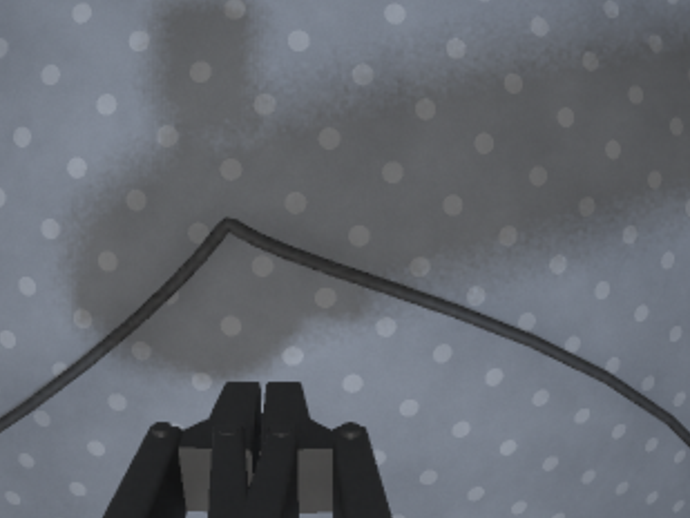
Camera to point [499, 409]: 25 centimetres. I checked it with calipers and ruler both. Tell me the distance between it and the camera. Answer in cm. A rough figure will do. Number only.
25
